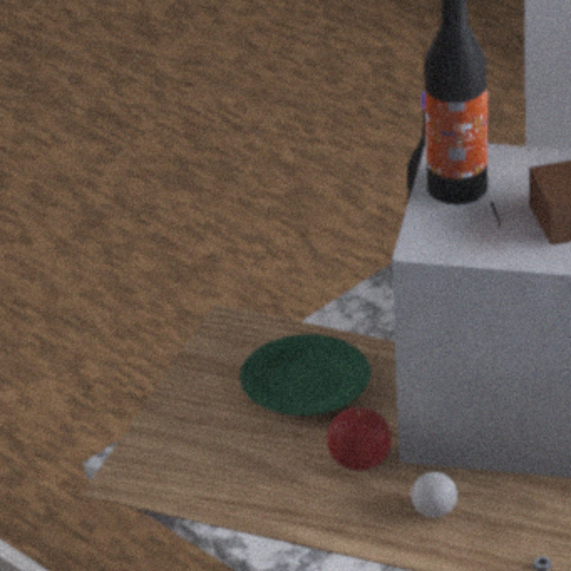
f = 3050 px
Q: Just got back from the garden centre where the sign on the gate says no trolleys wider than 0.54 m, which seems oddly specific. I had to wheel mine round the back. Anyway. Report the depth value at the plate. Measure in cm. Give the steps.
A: True span ~ 16.9 cm
Edges: (240, 374), (369, 374)
Span in pixels = 369 - 240 = 129 px
Depth = focal length * true span / span in pixels = 3050 * 16.9 / 129 = 399.6 cm
